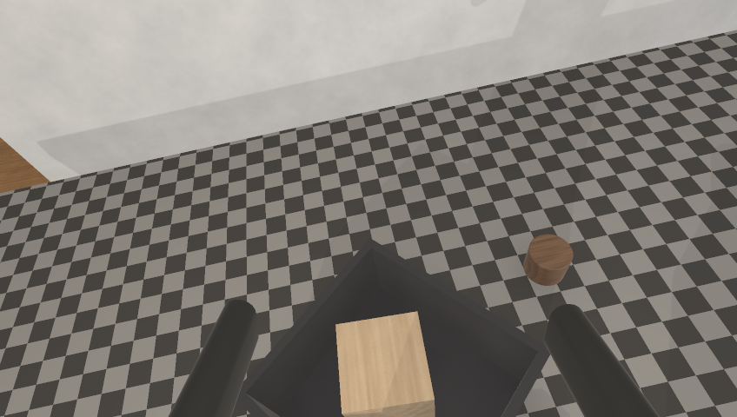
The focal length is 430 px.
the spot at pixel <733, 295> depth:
26.8 cm.
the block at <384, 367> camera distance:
22.1 cm.
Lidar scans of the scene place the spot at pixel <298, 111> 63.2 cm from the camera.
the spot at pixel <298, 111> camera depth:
63.2 cm.
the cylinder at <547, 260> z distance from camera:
27.3 cm.
